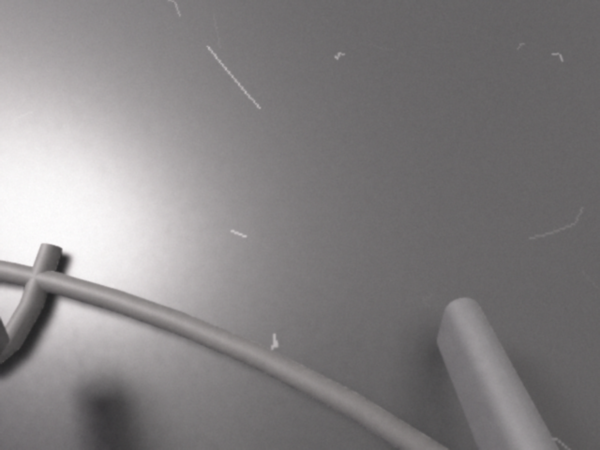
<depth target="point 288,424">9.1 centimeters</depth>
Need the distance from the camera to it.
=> 9.1 centimeters
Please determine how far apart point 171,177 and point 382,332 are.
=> approx. 6.6 centimeters
